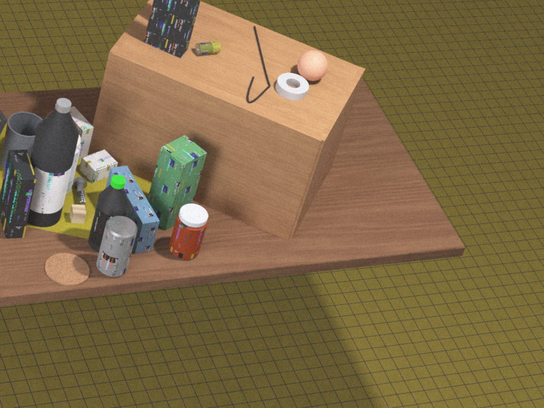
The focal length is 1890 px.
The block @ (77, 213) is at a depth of 4.04 metres.
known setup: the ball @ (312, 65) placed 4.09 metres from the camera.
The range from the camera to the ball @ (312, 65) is 4.09 metres.
